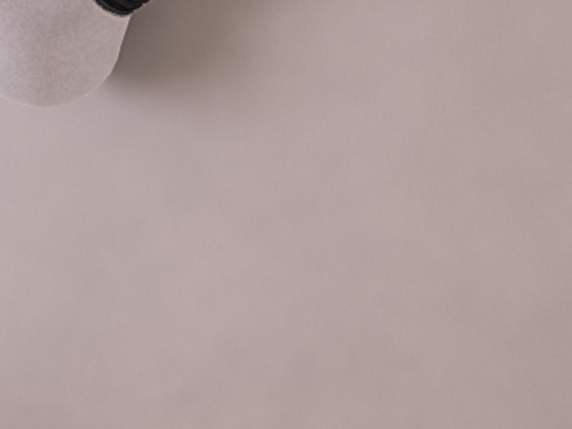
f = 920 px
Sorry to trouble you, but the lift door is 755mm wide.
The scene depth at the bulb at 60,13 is 214mm.
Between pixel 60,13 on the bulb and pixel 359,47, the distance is 67mm.
